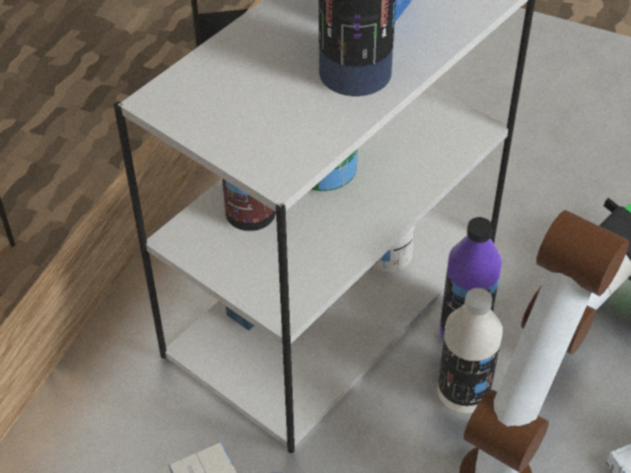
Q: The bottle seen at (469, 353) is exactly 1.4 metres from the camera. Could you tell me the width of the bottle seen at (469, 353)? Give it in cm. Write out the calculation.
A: Depth: about 140.0 cm (as stated)
Edges: (442, 345), (497, 355)
Apparent size = sqrt((497 - 442)^2 + (355 - 345)^2) = 56 px
Focal length: about 1160 px
True size = depth * apparent size / focal length = 140.0 * 56 / 1160 = 6.8 cm
